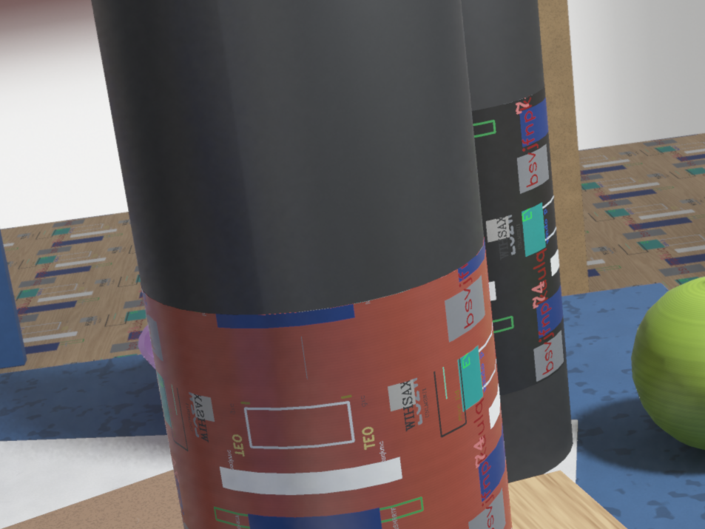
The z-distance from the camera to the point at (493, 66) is 0.499 m.
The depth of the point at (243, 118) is 0.289 m.
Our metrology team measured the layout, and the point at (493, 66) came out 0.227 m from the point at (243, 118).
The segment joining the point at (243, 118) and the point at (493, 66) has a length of 0.227 m.
